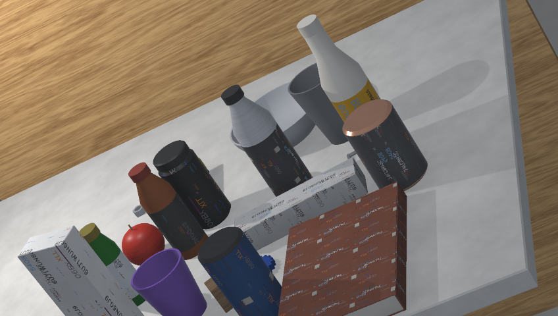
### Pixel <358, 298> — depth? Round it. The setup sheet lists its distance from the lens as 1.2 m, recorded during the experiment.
1.2 m

